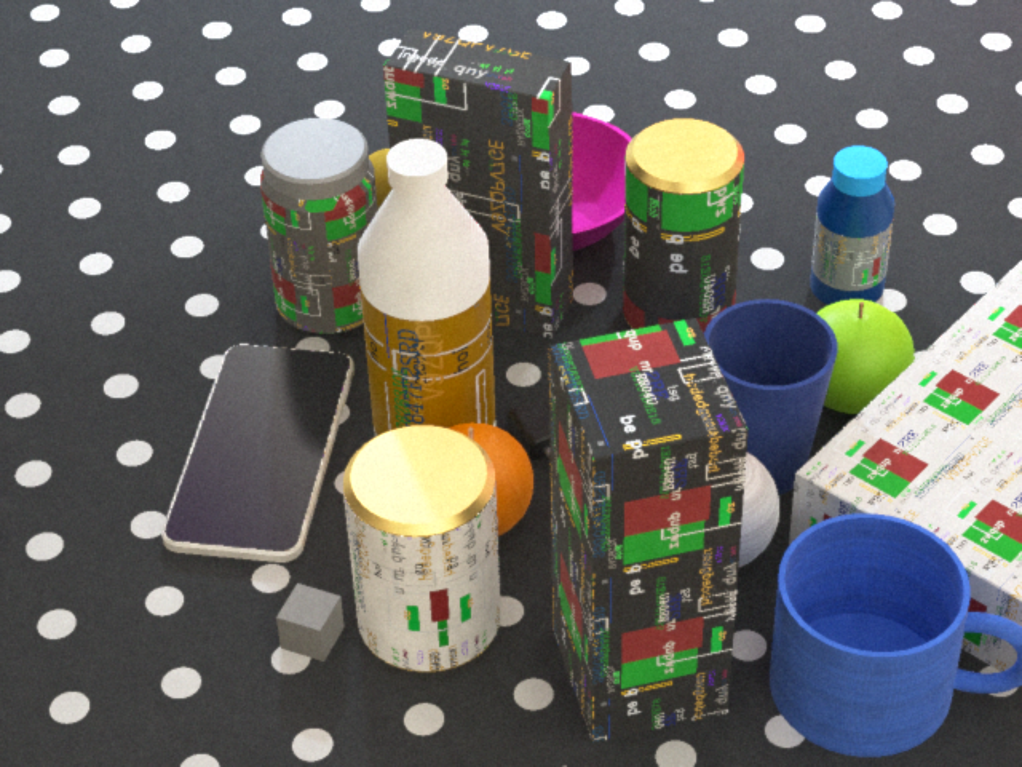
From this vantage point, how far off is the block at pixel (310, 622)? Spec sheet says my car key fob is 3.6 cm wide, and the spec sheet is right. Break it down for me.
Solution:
True size ~ 3.4 cm
Endpoints: (280, 612), (341, 631)
Size in pixels = sqrt((341 - 280)**2 + (631 - 612)**2) = 64 px
Focal length ~ 2200 px
Depth = focal length * true size / size in pixels = 2200 * 3.4 / 64 = 116.9 cm
